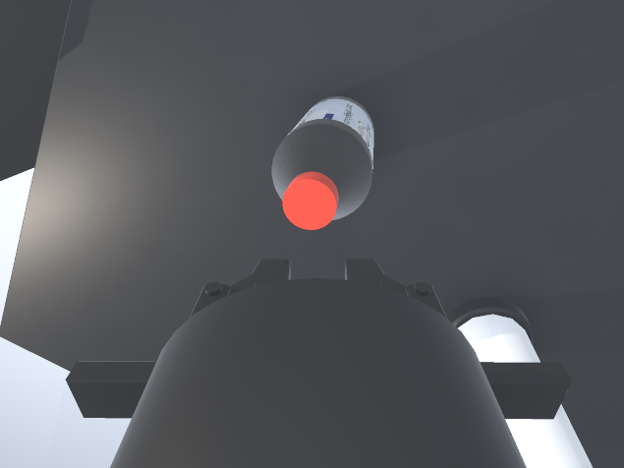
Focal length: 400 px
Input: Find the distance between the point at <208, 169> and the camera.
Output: Maybe 40cm.
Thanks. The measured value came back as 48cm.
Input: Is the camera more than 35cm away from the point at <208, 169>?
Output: yes
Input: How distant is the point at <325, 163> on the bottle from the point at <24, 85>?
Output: 89cm
